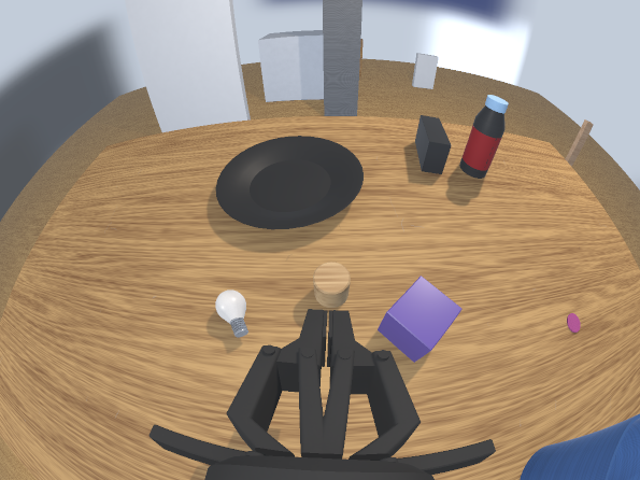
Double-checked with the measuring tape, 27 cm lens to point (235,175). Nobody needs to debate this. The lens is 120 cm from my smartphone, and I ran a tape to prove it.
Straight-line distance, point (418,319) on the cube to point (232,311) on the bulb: 12 cm.
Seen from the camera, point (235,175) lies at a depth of 27 cm.
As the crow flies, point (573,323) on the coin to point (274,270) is 29 cm.
